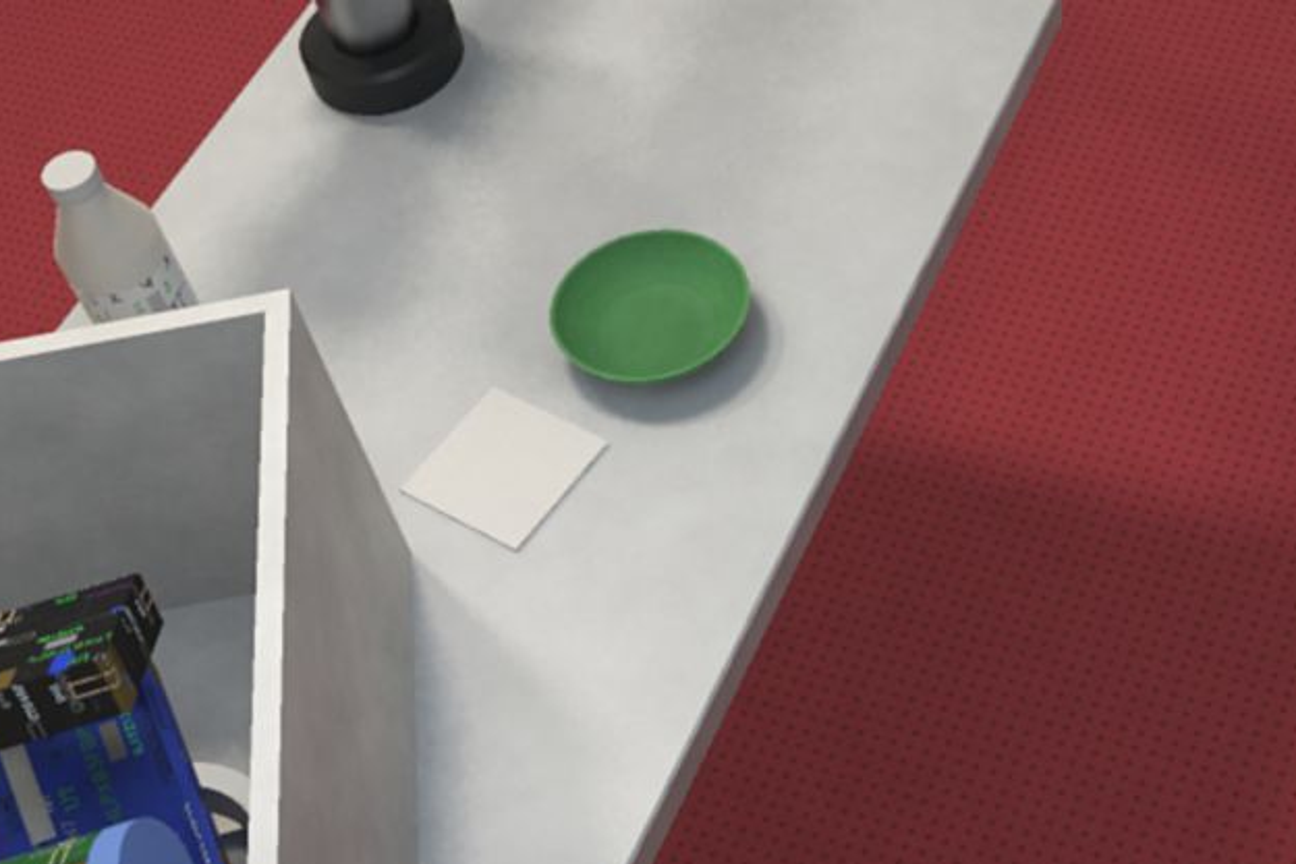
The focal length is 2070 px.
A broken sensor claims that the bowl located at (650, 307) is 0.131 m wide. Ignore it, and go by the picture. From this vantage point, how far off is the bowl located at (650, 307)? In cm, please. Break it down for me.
Real size ≈ 11.8 cm
Edge pixels: (550, 307), (747, 307)
Size in pixels = 747 - 550 = 197 px
Depth = focal length · real size / size in pixels = 2070 · 11.8 / 197 = 124.0 cm
